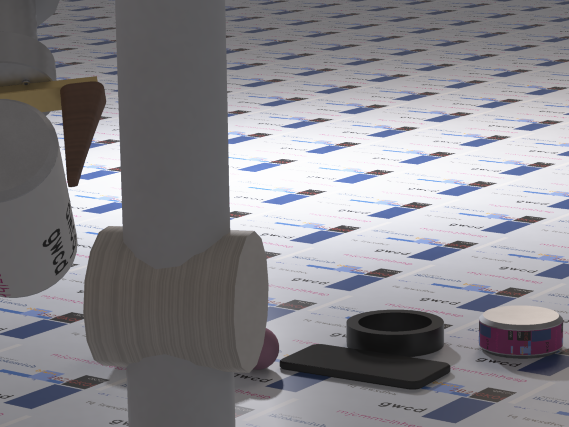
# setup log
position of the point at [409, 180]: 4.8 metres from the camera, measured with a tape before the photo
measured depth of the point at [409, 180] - 4.8 metres
